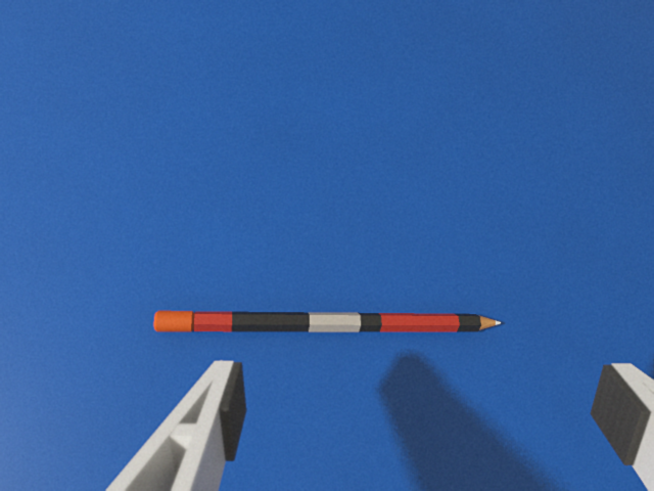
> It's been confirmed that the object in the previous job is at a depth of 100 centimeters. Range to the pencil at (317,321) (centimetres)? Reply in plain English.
It's roughly 19.3 centimeters from the lens.
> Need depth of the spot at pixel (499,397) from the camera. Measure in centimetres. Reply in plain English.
That's 20.5 centimeters.
